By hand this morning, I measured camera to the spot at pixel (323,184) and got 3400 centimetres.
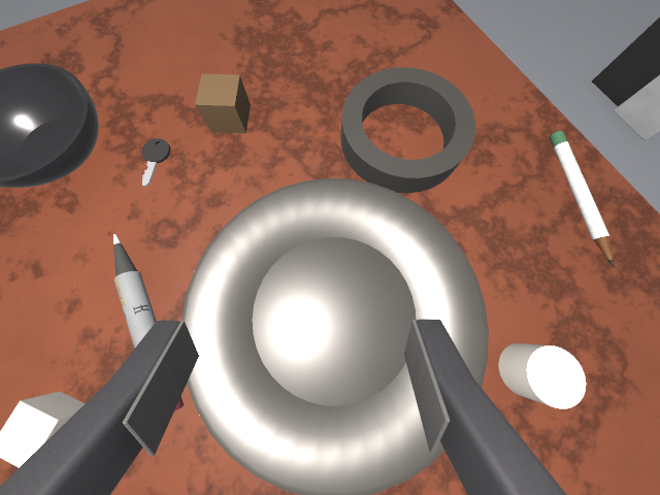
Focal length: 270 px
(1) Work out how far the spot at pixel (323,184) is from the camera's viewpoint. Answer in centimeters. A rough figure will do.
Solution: 3400 centimetres can't be right. It looks like about 21 centimetres.
